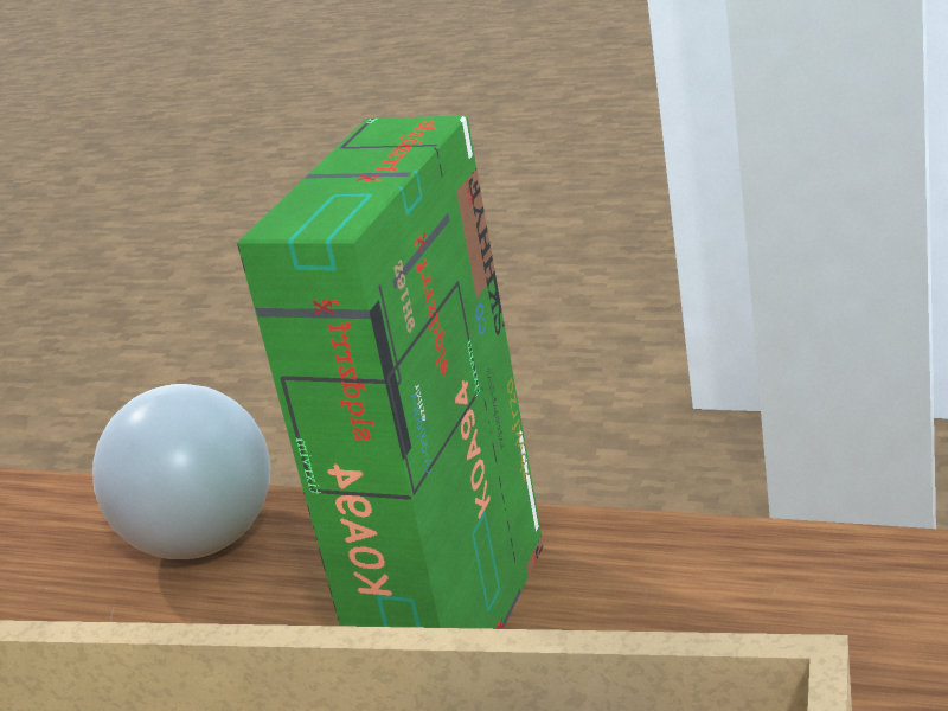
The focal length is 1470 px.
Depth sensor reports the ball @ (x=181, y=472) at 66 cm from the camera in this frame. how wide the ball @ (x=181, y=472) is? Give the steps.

Depth = 66.0 cm (from the question)
Edges: (93, 471), (269, 471)
Span in pixels = 269 - 93 = 176 px
Actual span = depth × span in pixels / focal length = 66.0 × 176 / 1470 = 7.9 cm
